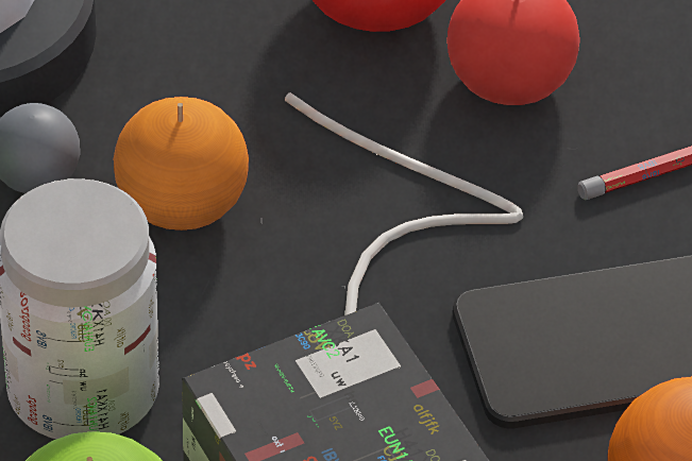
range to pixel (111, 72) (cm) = 138.4
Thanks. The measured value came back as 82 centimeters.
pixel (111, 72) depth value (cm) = 82
